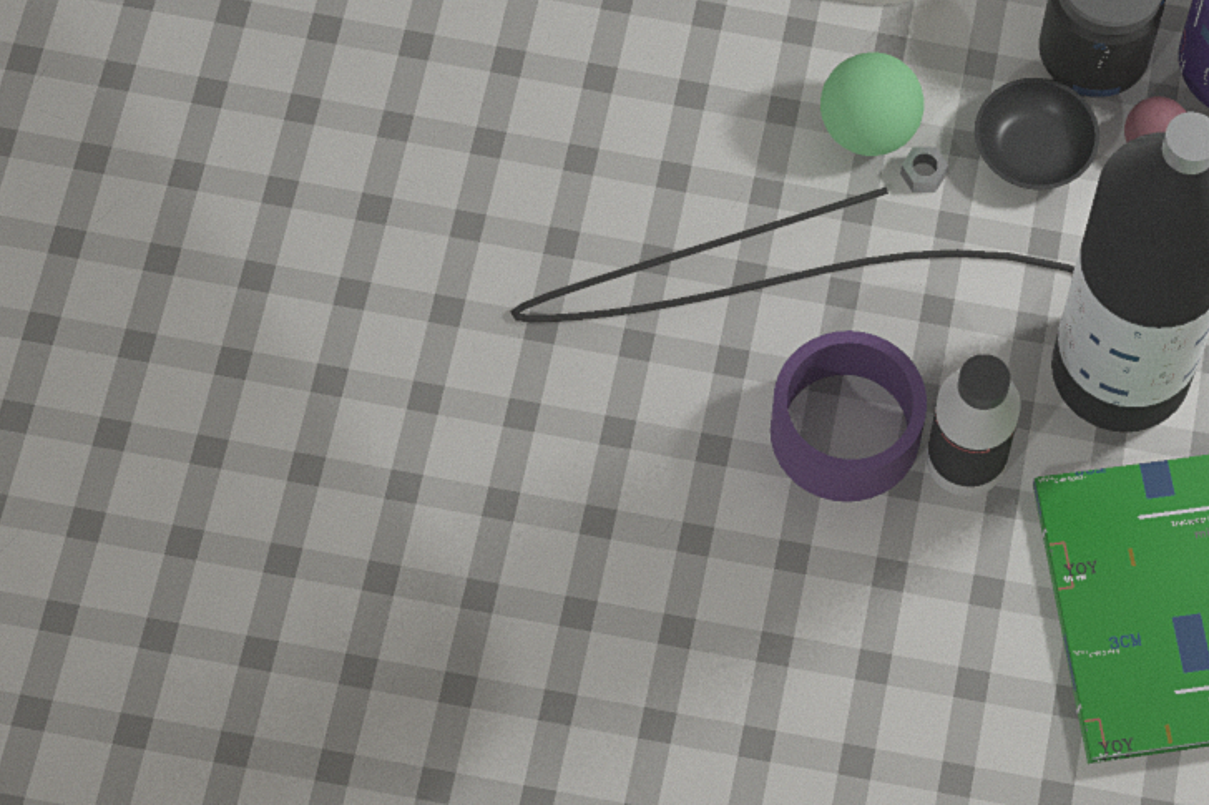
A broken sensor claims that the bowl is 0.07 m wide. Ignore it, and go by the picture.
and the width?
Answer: 0.08 m
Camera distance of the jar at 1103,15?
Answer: 2.27 m
